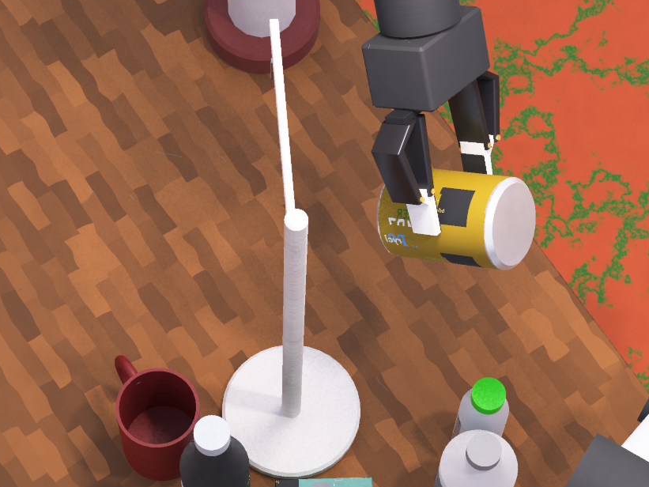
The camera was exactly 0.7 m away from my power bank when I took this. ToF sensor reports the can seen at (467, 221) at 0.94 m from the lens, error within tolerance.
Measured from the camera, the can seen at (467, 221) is 0.94 m away.
